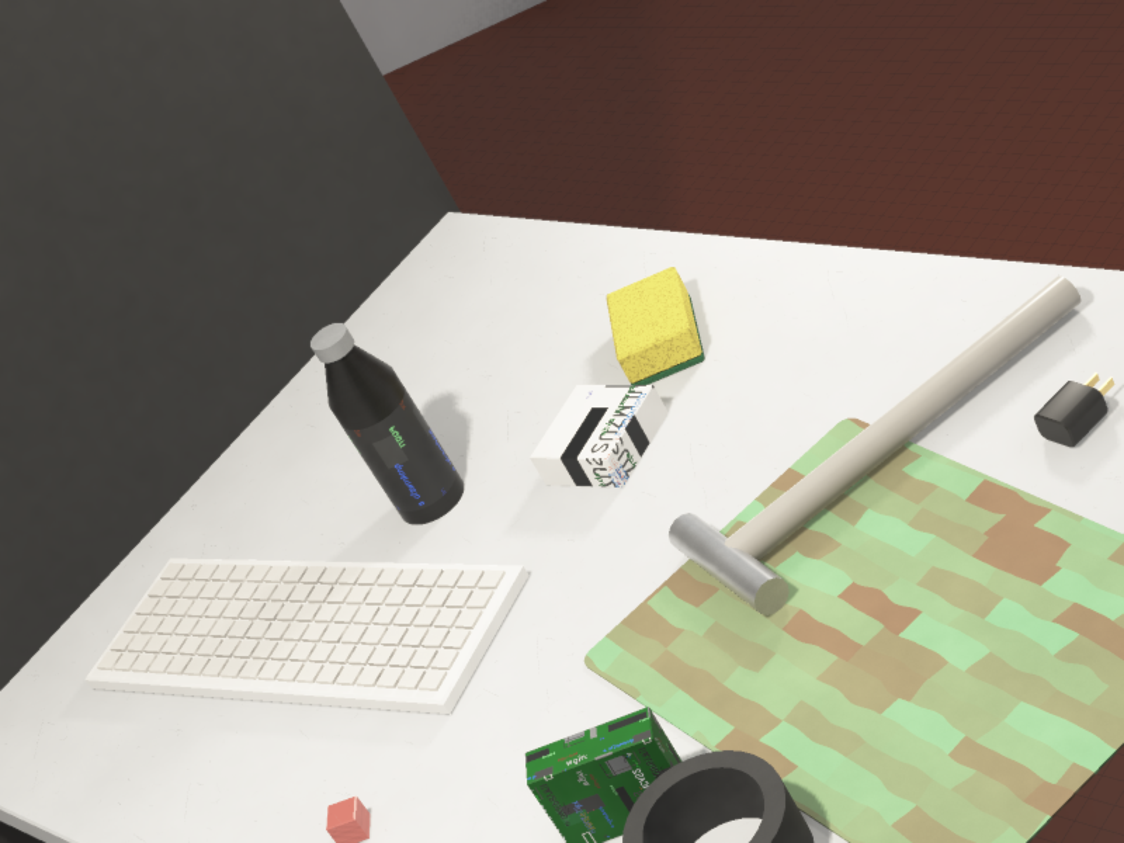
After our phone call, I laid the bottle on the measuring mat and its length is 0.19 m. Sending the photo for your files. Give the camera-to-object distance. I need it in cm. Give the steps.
Real span = 19.0 cm, as given
Edges: (323, 328), (442, 515)
Span in the image = √((442 − 323)² + (515 − 328)²) = 222 px
Focal length ≈ 2190 px
Distance = focal length × real span / span in the image = 2190 × 19.0 / 222 = 187.4 cm
